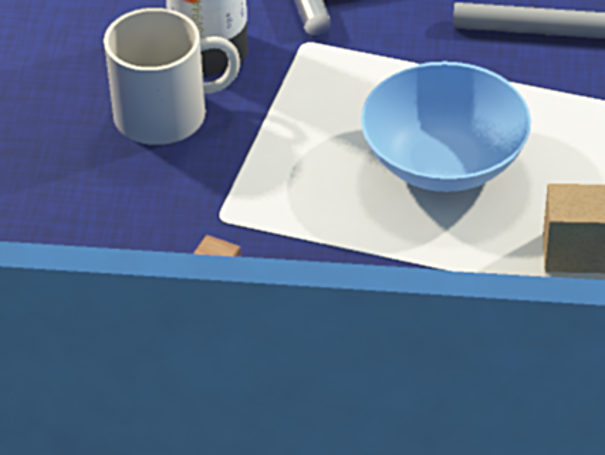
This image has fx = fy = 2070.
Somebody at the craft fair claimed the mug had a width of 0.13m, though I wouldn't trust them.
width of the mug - 0.11m
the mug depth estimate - 1.91m
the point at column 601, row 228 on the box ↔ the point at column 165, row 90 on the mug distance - 0.43m
